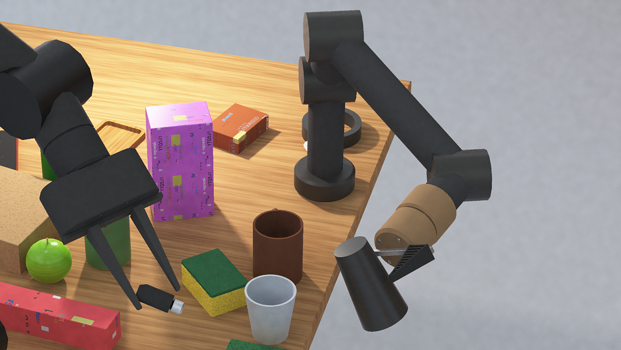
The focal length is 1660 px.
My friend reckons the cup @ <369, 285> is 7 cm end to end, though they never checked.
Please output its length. 13 cm.
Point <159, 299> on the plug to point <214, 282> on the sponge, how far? 52 cm.
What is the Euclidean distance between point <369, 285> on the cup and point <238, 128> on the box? 60 cm.
